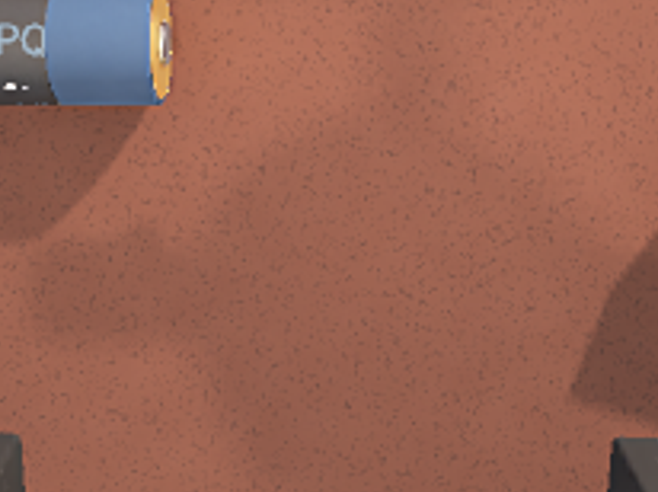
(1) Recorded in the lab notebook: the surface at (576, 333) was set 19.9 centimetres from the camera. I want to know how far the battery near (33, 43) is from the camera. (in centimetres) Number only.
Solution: 15.7
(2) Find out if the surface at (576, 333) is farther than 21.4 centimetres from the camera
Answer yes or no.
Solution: no
